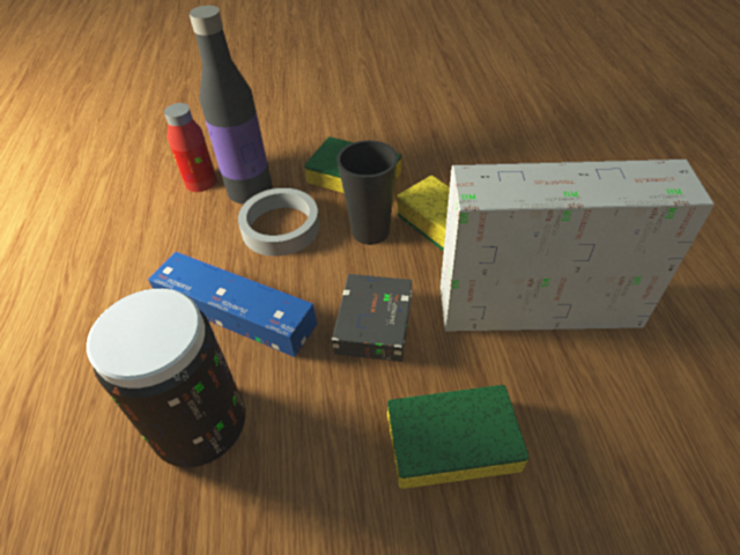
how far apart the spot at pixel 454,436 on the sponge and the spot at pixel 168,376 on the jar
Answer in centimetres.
23.5 centimeters

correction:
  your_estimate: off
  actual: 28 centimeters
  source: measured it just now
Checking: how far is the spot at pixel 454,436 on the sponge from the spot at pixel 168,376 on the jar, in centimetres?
28 centimeters

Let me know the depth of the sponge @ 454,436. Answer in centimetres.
54.7 centimeters

